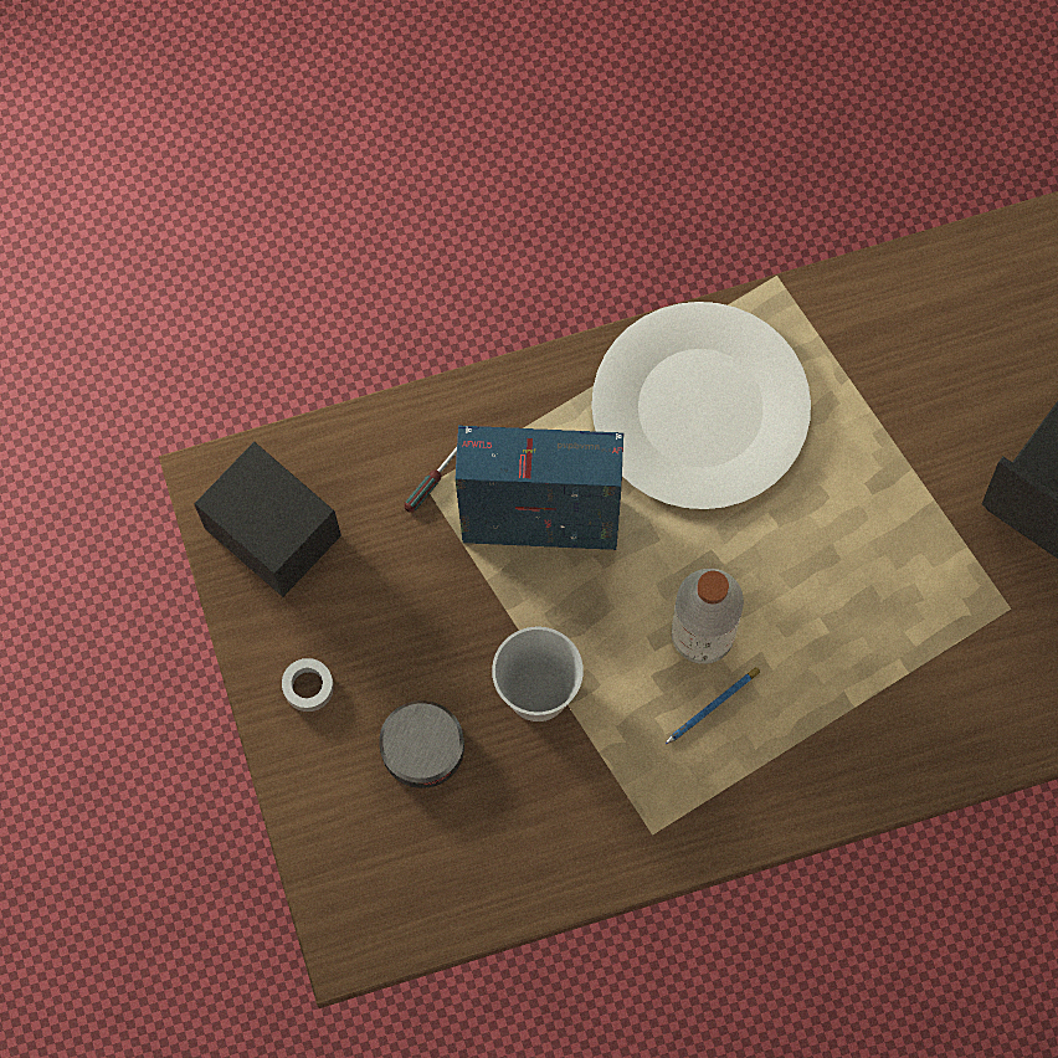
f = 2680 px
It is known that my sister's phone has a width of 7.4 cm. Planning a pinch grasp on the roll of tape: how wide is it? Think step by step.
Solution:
Depth ≈ 272.3 cm
Edge pixels: (289, 666), (326, 703)
Span in pixels = √((326 − 289)² + (703 − 666)²) = 52 px
Actual span = depth × span in pixels / focal length = 272.3 × 52 / 2680 = 5.3 cm
